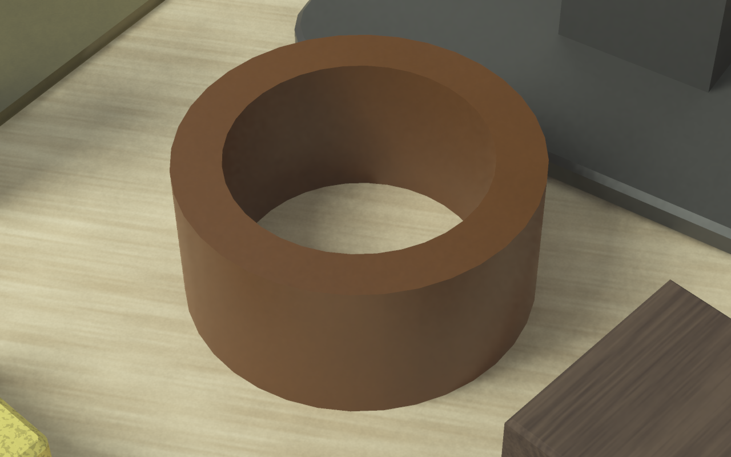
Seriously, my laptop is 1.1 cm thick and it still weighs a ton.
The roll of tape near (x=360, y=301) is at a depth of 40.7 cm.
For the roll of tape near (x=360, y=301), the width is 10 cm.
